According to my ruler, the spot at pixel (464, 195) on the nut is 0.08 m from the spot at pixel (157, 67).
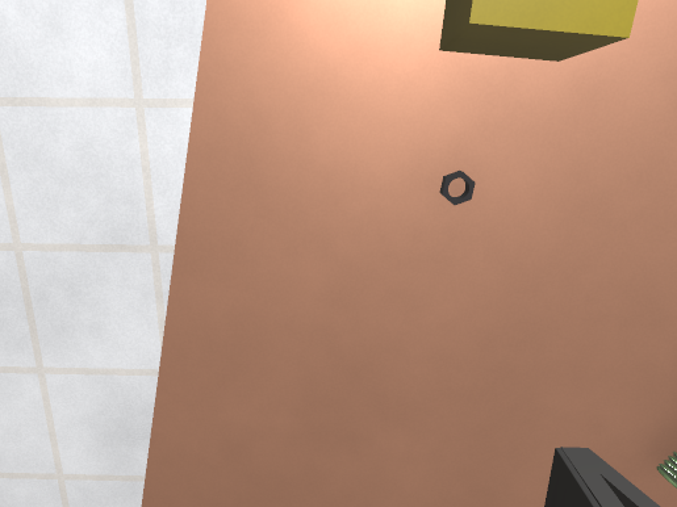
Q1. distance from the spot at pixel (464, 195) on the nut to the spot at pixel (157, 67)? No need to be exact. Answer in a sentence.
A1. Taking depth into account, the spot at pixel (464, 195) on the nut and the spot at pixel (157, 67) are 0.08 m apart.

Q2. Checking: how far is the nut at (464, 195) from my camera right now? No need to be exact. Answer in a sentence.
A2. The range from the camera to the nut at (464, 195) is 0.11 m.

